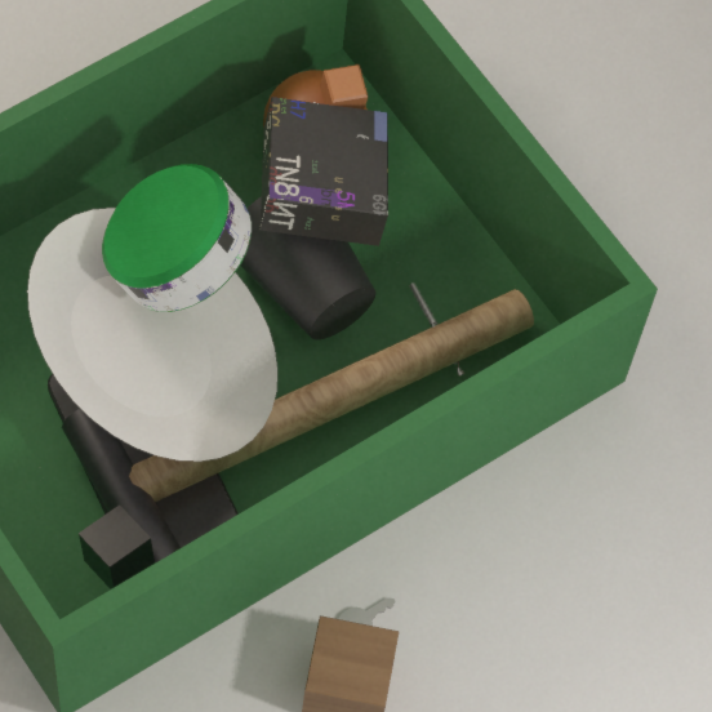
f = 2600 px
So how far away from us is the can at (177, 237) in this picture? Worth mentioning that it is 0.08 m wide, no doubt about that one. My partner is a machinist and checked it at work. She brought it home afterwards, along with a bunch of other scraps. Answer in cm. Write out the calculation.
Actual size = 8.0 cm (your figure)
Endpoints: (124, 289), (227, 186)
Size in the image = sqrt((227 - 124)**2 + (289 - 186)**2) = 146 px
Depth = focal length * actual size / size in the image = 2600 * 8.0 / 146 = 142.5 cm
